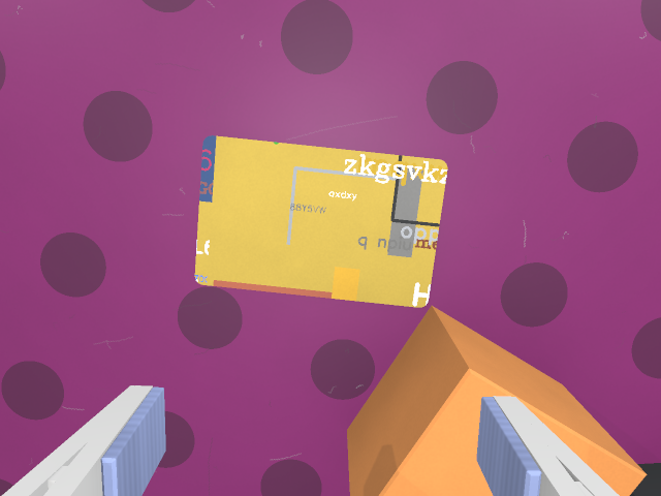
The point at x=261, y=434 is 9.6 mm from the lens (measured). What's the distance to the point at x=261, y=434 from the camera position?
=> Roughly 214 mm. The 9.6 mm figure must have the wrong number or unit.
